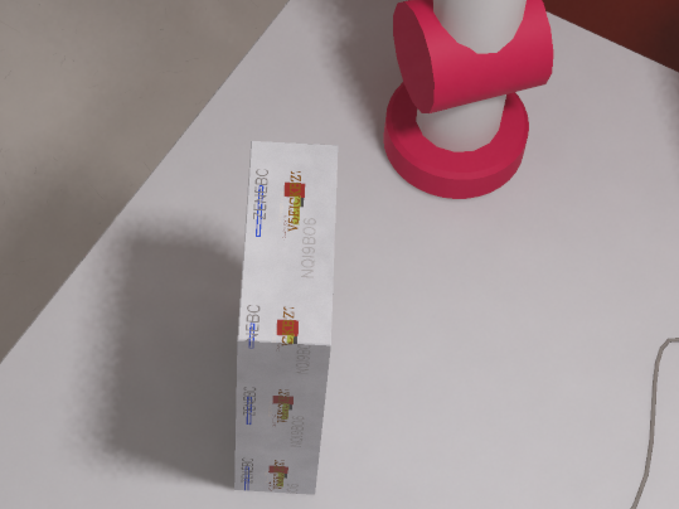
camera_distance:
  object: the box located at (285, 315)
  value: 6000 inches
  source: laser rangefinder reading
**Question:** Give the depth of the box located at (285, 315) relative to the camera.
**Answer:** Roughly 45.3 inches. The 6000 inches figure must have the wrong number or unit.

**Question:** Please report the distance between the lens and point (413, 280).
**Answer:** Roughly 56.2 inches from the viewpoint.

